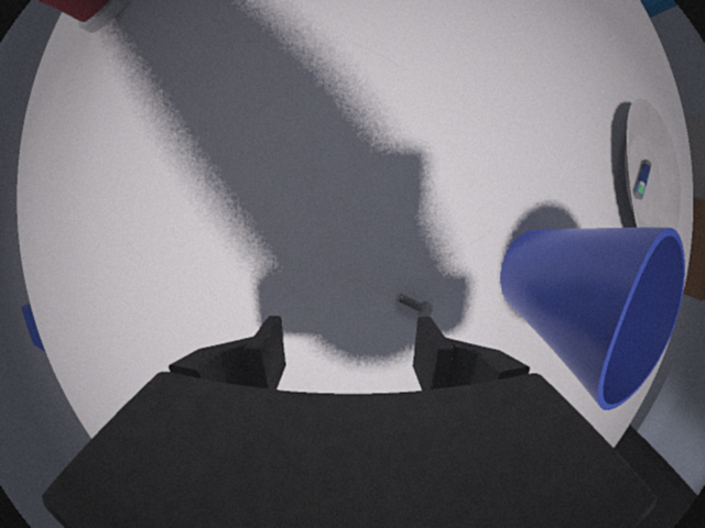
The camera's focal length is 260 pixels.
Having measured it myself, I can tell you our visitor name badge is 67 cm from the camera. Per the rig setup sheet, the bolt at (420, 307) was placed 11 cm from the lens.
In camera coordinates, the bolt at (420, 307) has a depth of 11 cm.
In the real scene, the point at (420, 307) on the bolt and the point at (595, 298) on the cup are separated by 7 cm, point to point.
